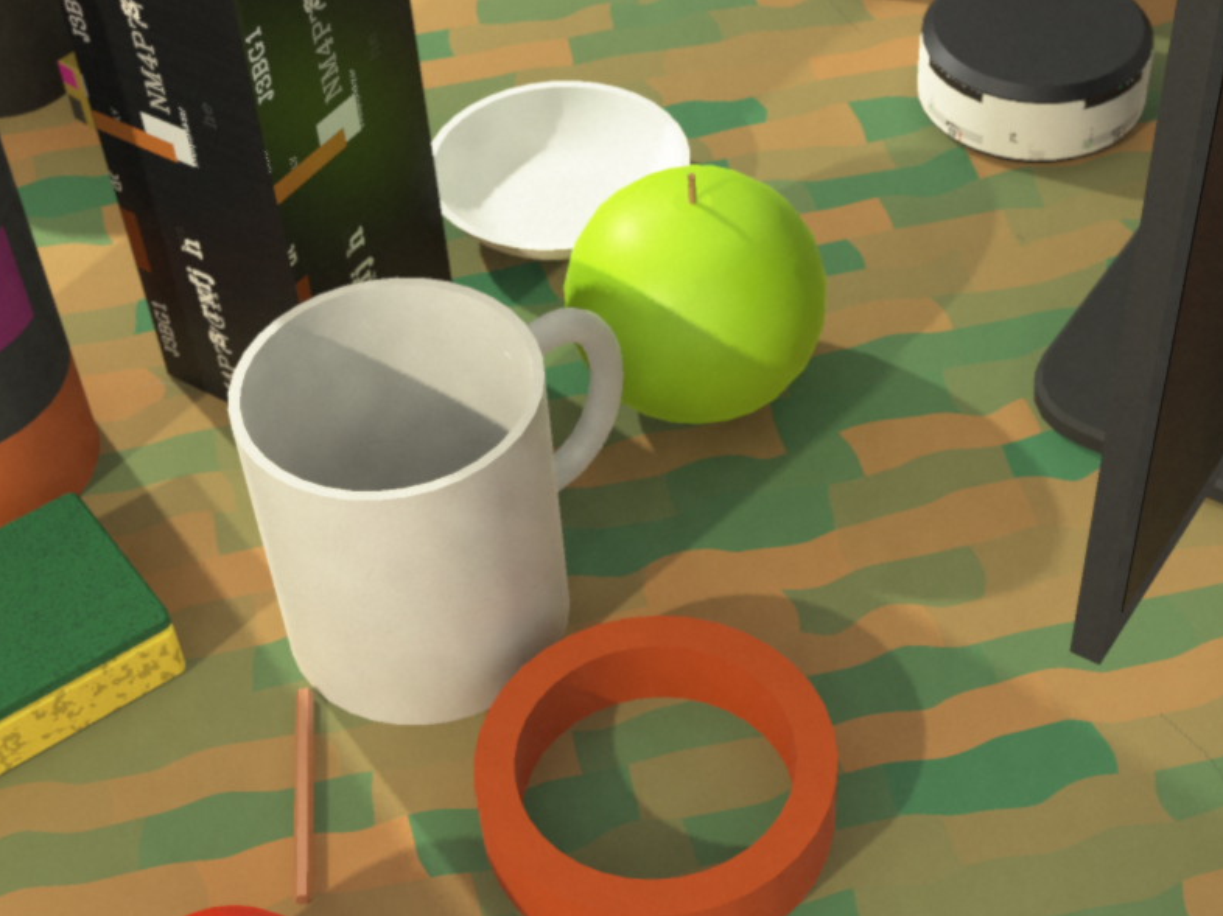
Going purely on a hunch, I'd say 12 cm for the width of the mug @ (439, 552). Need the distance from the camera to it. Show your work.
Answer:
Physical span ≈ 9.2 cm
Edge pixels: (243, 467), (560, 531)
Span in the image = √((560 - 243)² + (531 - 467)²) = 323 px
Focal length ≈ 2110 px
Distance = focal length · physical span / span in the image = 2110 · 9.2 / 323 = 60.1 cm
